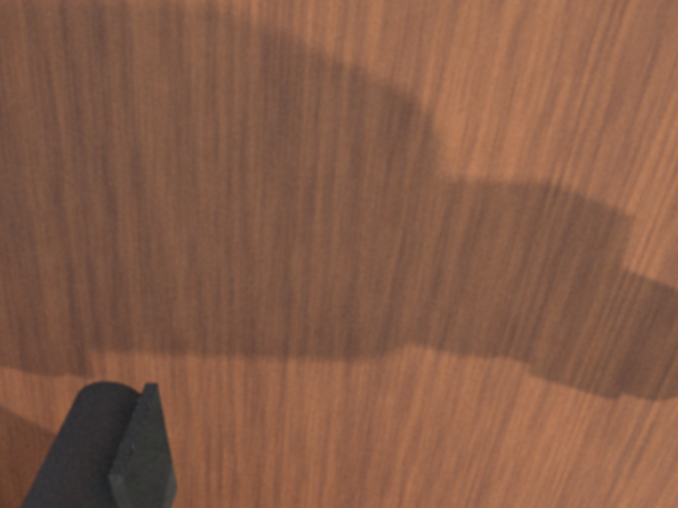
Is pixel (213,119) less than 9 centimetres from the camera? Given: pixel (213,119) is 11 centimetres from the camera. no
